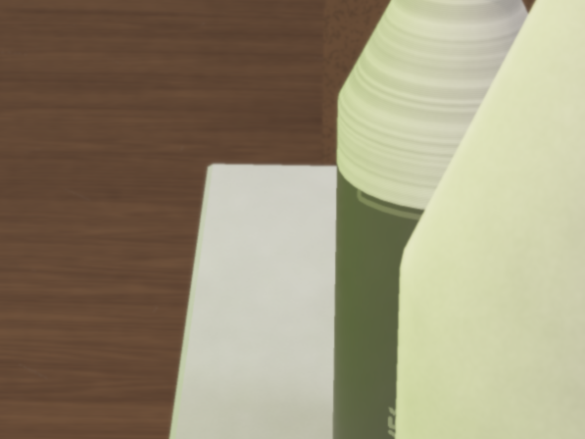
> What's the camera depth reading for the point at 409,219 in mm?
Around 600 millimetres.
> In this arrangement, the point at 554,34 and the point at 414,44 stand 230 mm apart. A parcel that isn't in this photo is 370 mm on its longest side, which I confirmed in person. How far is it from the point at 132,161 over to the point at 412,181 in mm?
I get 1882 millimetres.
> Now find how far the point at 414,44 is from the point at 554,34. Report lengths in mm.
It comes to 230 millimetres.
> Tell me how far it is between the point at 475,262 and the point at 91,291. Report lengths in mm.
1854 millimetres
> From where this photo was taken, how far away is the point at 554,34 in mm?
Depth: 344 millimetres.
